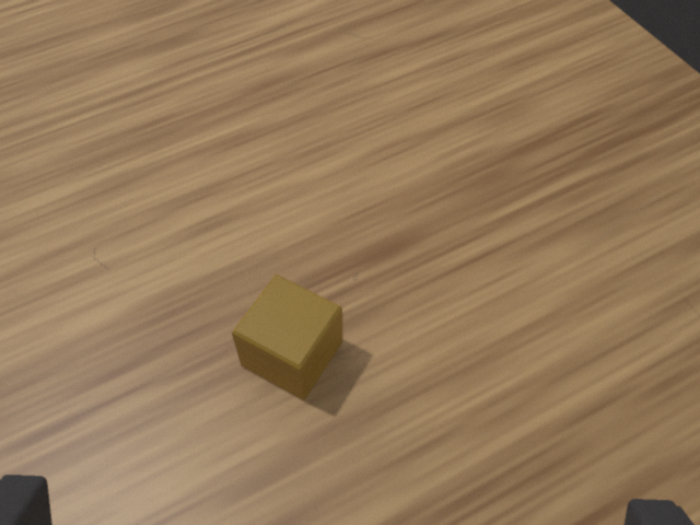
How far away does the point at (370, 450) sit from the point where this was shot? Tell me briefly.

Approximately 20.4 cm.

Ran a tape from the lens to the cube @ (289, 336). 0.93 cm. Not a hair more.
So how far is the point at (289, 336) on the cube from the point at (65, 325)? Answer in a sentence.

The distance is about 7.9 cm.

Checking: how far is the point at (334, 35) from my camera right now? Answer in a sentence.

Its depth is about 30.5 cm.

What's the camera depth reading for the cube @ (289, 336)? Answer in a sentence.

That 0.93 cm doesn't fit this picture. I'd estimate 19.9 cm.

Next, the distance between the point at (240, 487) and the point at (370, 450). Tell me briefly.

Roughly 3.8 cm in a straight line.

